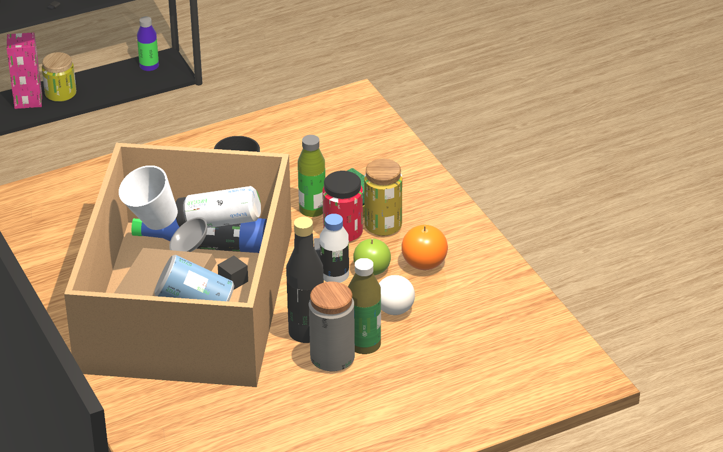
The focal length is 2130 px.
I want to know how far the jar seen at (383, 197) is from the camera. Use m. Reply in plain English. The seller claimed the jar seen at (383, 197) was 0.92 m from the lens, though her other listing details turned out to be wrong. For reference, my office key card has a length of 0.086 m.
Roughly 3.67 m.
